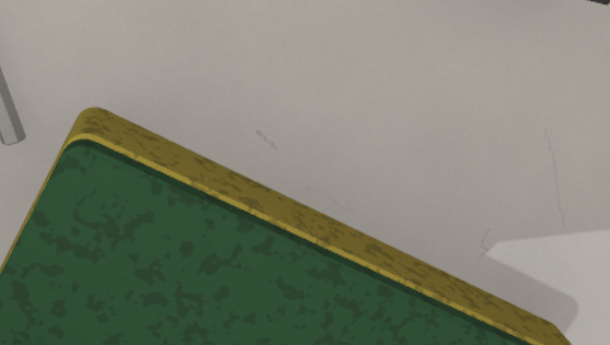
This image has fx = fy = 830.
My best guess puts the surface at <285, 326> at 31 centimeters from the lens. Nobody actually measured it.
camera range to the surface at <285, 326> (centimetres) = 15
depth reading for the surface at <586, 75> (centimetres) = 17
